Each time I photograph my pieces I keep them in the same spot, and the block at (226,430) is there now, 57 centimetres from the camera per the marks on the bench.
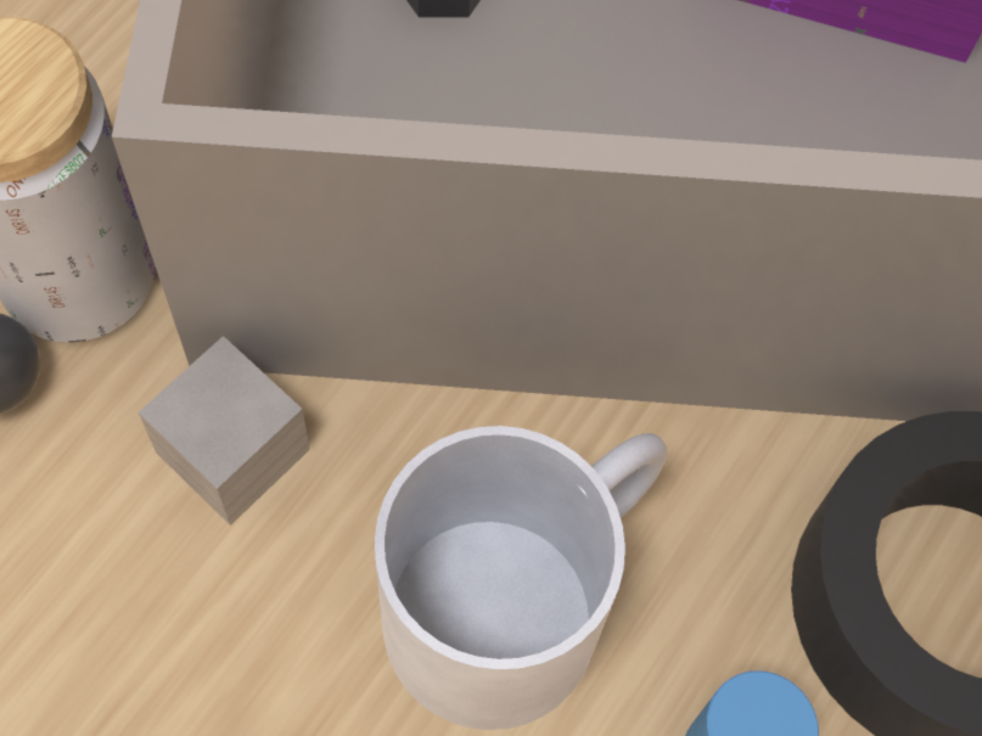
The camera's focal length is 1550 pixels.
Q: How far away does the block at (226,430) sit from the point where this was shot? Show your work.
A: Depth = 57.0 cm (given)
There's nothing to calculate: the depth is 57.0 cm.
